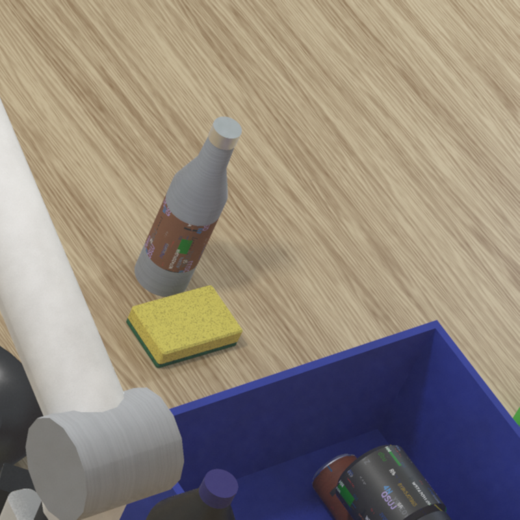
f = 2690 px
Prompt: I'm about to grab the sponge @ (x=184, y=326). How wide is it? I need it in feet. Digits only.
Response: 0.2

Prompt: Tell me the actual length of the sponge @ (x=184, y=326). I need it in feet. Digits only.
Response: 0.3

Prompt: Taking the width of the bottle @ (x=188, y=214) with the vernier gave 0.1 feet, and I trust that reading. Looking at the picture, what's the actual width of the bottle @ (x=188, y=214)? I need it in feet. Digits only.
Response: 0.1

